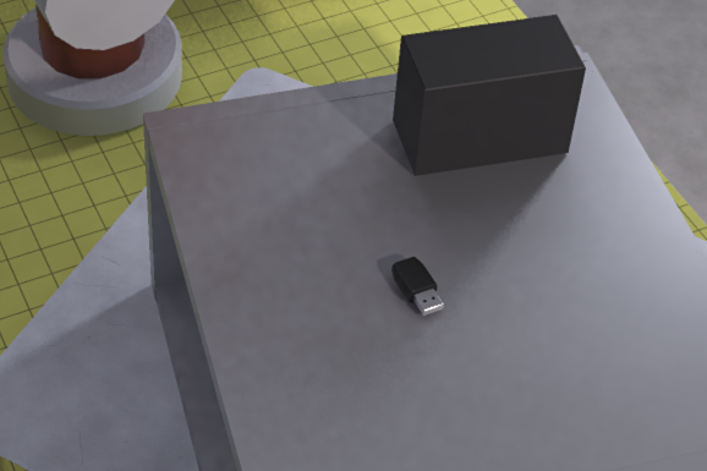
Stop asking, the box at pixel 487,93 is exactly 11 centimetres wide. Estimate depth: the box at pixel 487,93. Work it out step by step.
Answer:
Physical size = 11.0 cm (as stated)
Opposite edges: (395, 107), (582, 82)
Apparent size = √((582 − 395)² + (107 − 82)²) = 189 px
Focal length ≈ 1610 px
Depth = focal length × physical size / apparent size = 1610 × 11.0 / 189 = 93.7 cm
